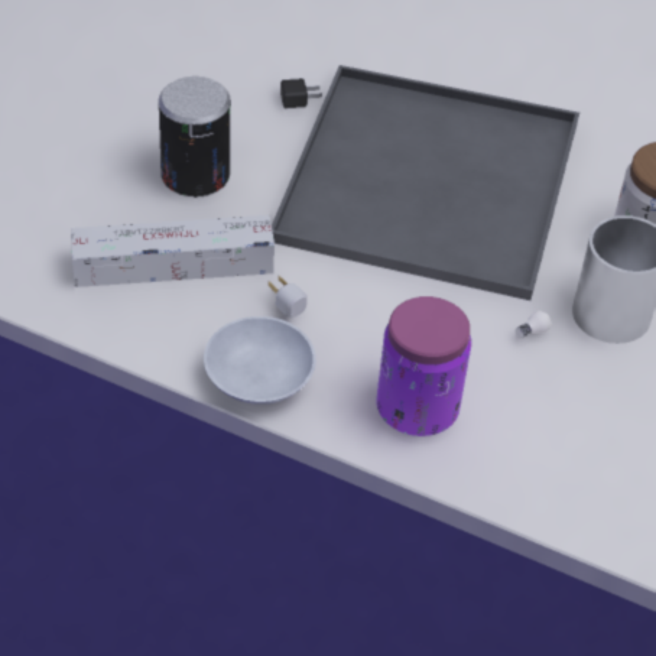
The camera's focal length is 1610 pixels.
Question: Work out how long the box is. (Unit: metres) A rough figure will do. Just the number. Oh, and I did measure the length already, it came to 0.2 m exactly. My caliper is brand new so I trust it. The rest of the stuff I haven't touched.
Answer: 0.2

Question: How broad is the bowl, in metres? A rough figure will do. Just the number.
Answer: 0.1

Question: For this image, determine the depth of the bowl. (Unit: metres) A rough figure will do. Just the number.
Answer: 1.6

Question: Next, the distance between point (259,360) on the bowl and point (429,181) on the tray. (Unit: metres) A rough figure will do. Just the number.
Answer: 0.3

